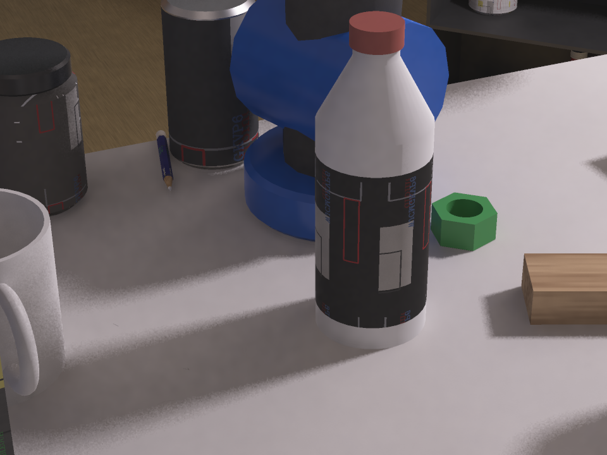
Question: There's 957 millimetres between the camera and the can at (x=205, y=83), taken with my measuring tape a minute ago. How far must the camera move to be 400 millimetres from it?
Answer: 557 millimetres.

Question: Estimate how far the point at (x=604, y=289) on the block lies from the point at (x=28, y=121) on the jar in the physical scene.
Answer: Approximately 382 millimetres.

